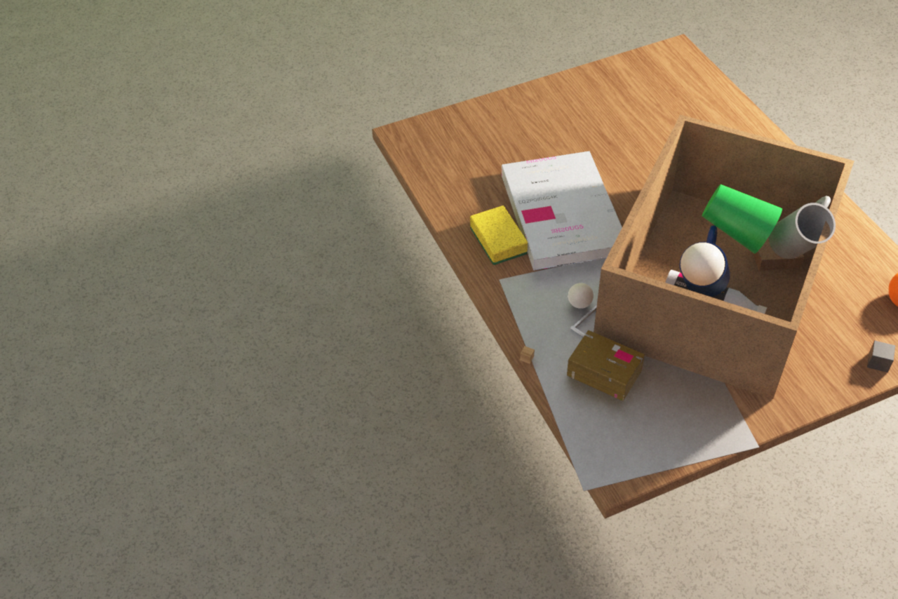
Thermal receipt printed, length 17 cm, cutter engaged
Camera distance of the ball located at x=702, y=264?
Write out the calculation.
Physical size ≈ 6.4 cm
Edge pixels: (687, 279), (717, 249)
Size in the image = √((717 − 687)² + (279 − 249)²) = 42 px
Focal length ≈ 1060 px
Depth = focal length × physical size ÷ size in the image = 1060 × 6.4 ÷ 42 = 161.5 cm
